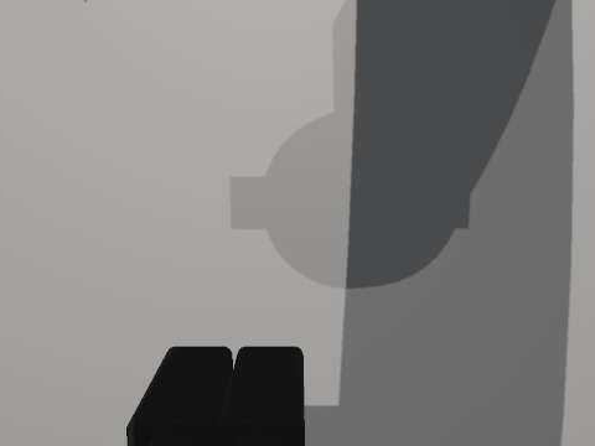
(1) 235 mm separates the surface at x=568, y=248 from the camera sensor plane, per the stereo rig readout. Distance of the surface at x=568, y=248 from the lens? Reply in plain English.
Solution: The depth of the surface at x=568, y=248 is 235 mm.
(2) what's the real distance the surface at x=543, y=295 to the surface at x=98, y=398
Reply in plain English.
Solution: The 3D distance between the surface at x=543, y=295 and the surface at x=98, y=398 comes to 186 mm.
